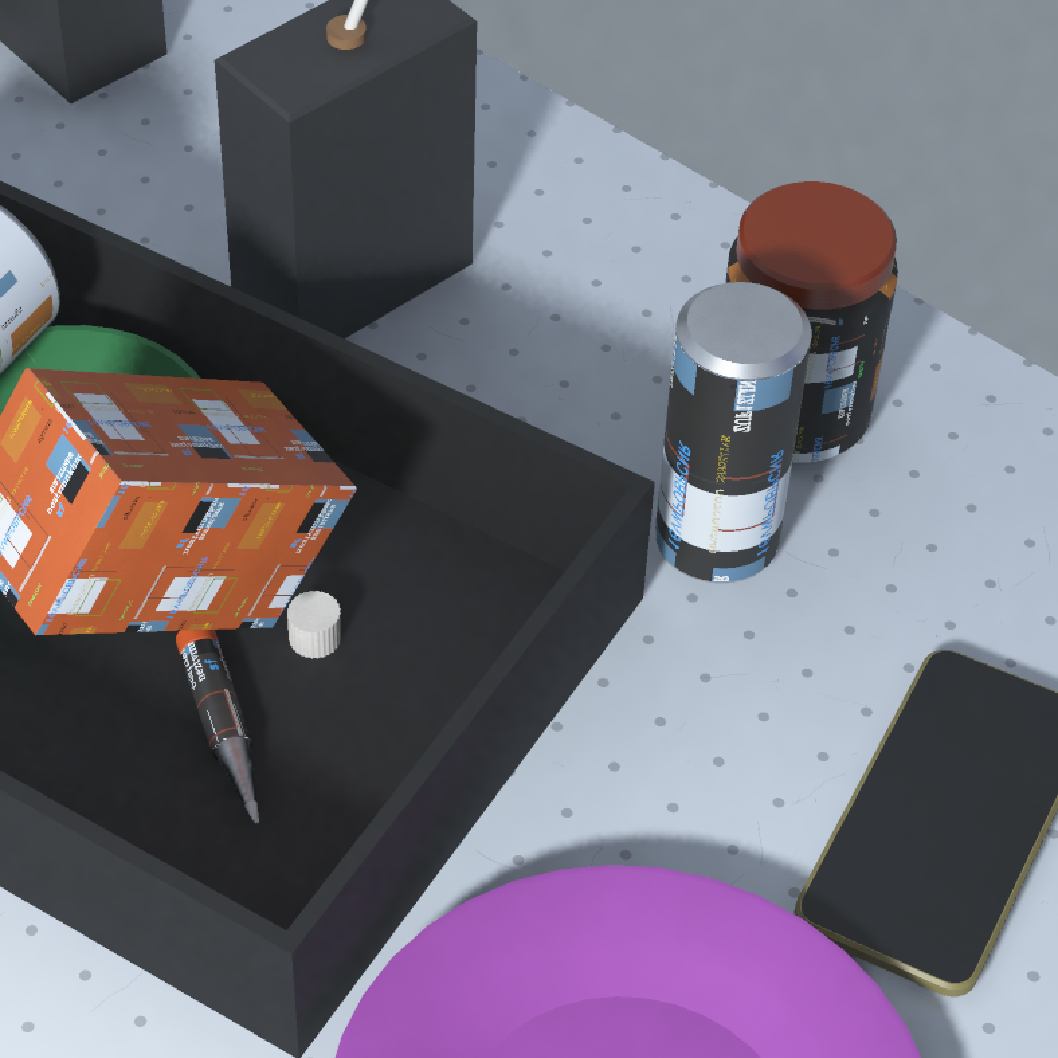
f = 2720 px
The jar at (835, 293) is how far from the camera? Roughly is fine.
~112 centimeters.
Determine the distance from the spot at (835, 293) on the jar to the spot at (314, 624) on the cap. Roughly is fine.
~25 centimeters.
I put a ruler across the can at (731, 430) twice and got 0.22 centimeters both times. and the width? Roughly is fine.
It looks closer to 5 centimeters, so I'd double-check that 0.22 centimeters.
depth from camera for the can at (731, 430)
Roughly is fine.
~108 centimeters.
